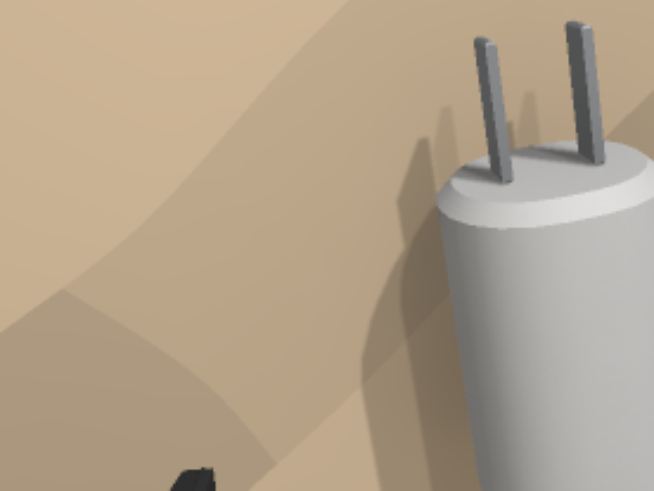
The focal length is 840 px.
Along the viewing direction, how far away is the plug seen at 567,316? Roughly 10.2 centimetres
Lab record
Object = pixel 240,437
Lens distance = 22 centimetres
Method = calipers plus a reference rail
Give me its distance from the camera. 22 centimetres
